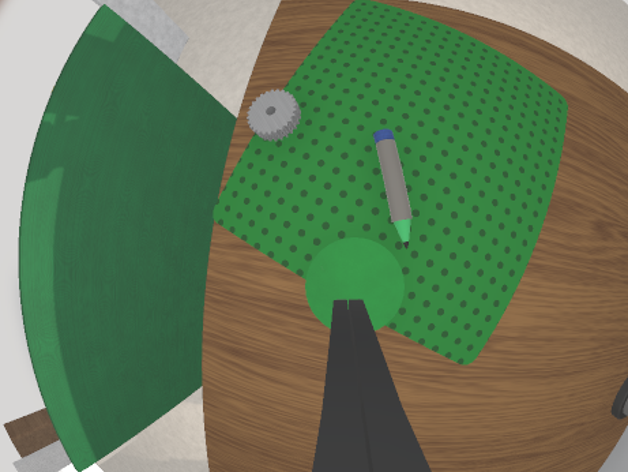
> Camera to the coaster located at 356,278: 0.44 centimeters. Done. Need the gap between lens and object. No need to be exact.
Roughly 23 centimeters. The 0.44 centimeters figure must have the wrong number or unit.
